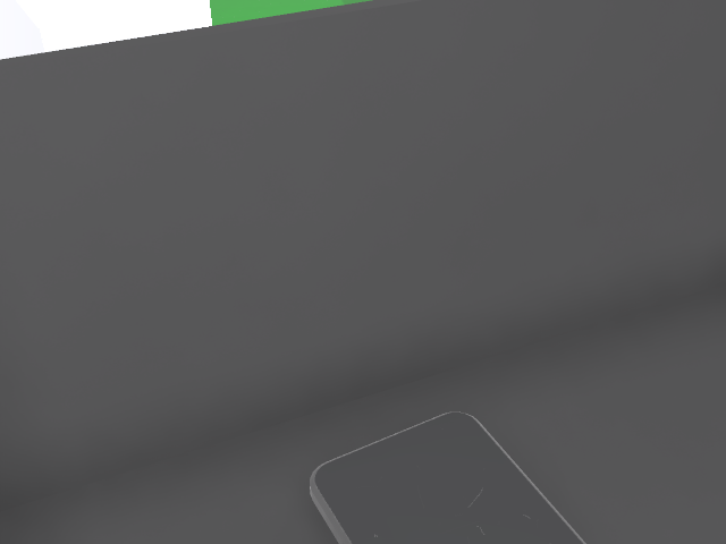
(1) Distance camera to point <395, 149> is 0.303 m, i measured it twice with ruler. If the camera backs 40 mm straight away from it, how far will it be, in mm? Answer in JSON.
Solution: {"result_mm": 343}
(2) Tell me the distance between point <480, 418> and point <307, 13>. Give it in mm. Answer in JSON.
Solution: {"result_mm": 179}
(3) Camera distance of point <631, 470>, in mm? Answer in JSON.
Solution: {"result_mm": 335}
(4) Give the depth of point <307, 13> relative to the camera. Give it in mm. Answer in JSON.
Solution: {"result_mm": 267}
